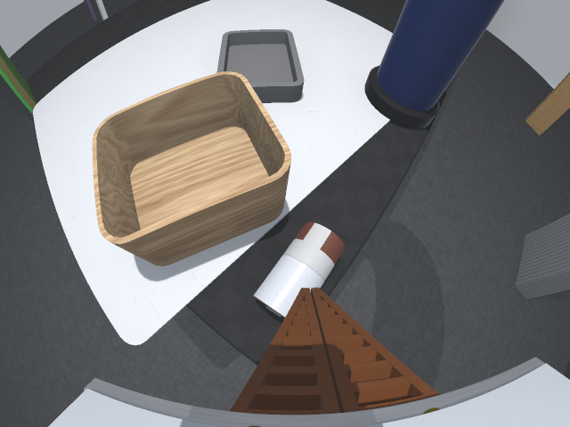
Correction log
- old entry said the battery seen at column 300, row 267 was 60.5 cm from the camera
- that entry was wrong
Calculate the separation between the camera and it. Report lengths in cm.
15.1 cm.
